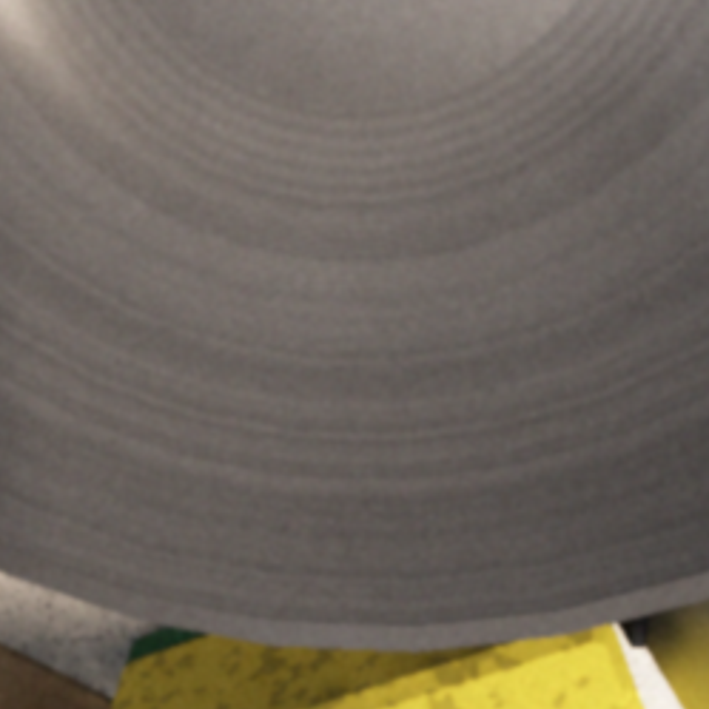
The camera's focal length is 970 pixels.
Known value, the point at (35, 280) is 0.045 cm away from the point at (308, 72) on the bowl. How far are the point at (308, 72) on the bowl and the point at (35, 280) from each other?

Roughly 0.045 m. The 0.045 cm figure must have the wrong number or unit.

